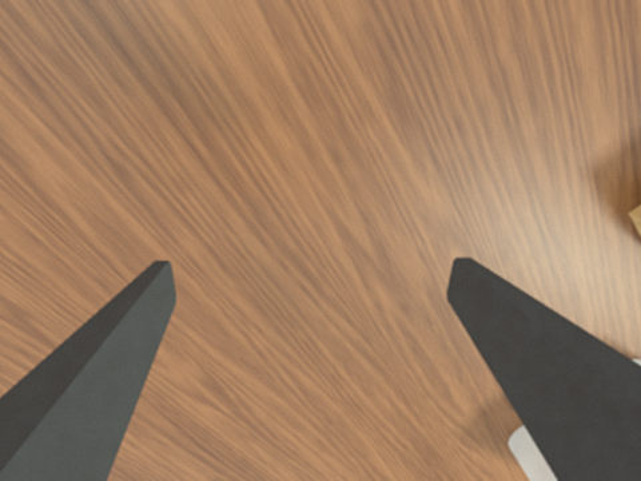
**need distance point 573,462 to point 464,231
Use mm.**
about 137 mm

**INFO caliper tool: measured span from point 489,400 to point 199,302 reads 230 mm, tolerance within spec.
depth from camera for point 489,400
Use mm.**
about 285 mm

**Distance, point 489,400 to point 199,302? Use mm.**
230 mm

